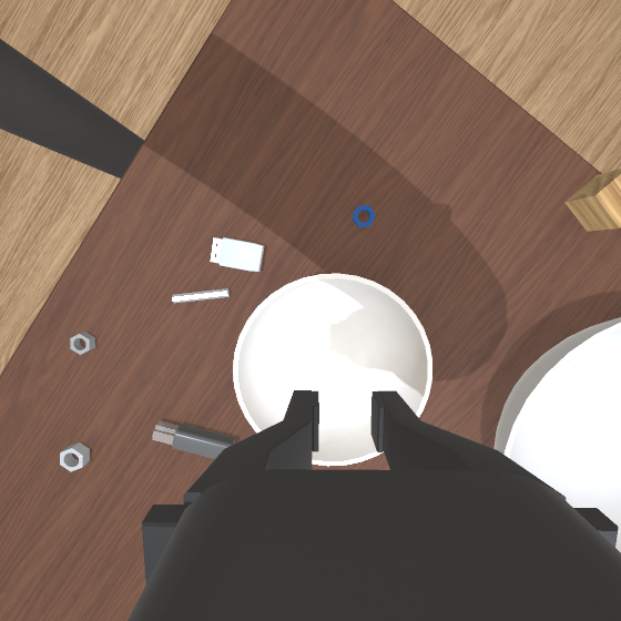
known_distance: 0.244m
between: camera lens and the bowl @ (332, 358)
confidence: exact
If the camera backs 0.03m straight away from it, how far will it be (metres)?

0.274m.

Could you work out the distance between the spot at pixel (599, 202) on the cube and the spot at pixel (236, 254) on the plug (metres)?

0.221m.

